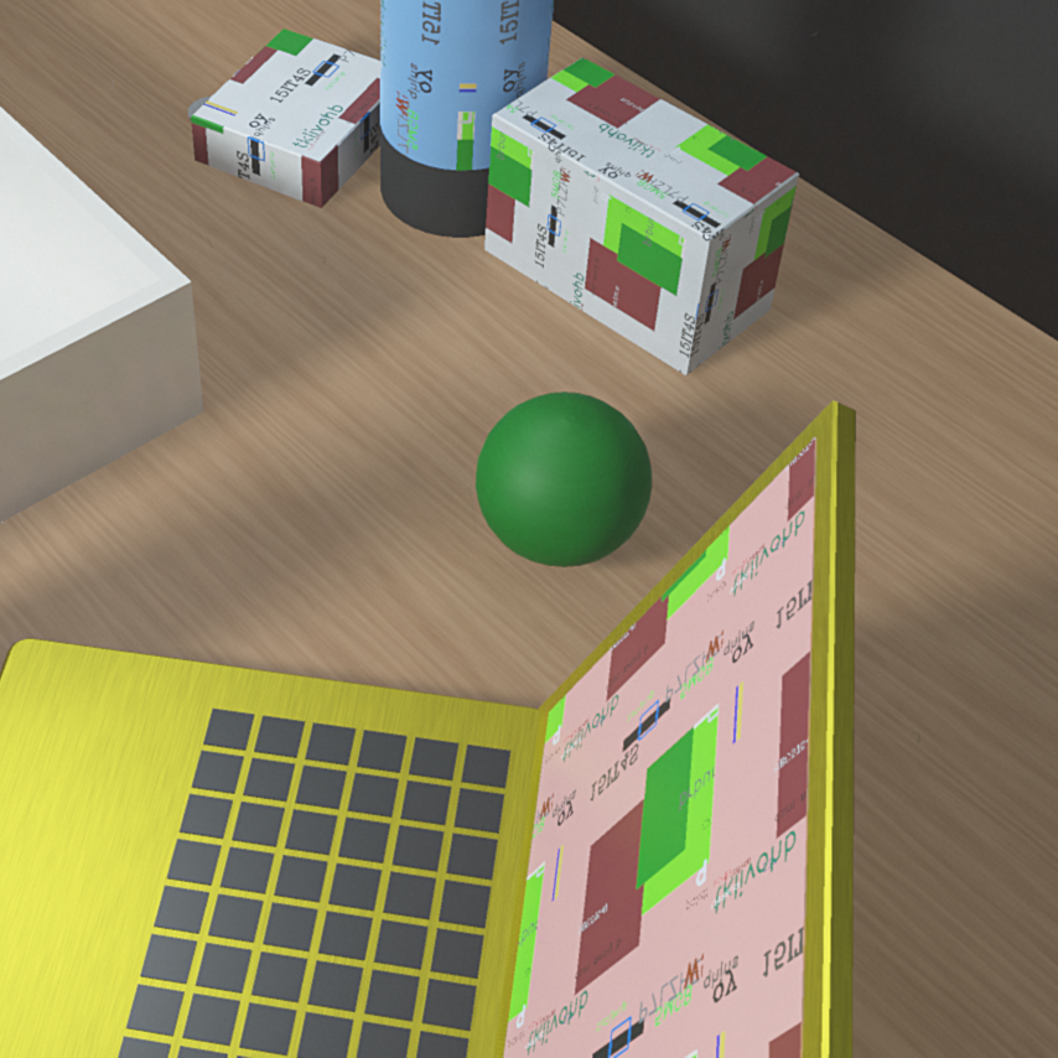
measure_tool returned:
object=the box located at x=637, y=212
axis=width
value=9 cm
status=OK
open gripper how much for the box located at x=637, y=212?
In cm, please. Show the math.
Physical span = 9.0 cm (from the question)
Answer: 9.0 cm
